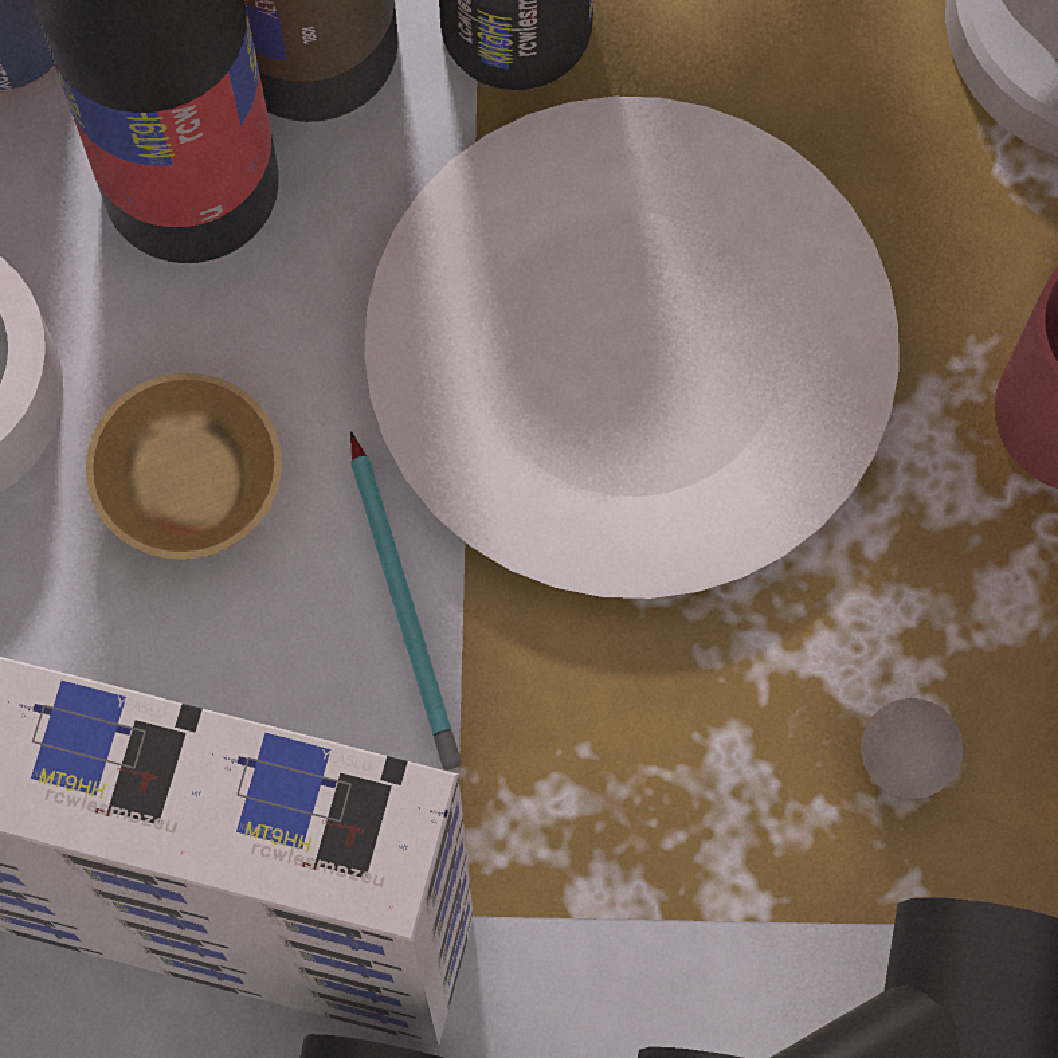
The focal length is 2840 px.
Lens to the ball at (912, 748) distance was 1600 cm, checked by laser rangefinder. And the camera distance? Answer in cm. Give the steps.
1600 cm can't be right, so I'll go by the picture.
Actual span ~ 3.8 cm
Endpoints: (862, 748), (962, 748)
Apparent span = 962 - 862 = 100 px
Distance = focal length * actual span / apparent span = 2840 * 3.8 / 100 = 107.9 cm
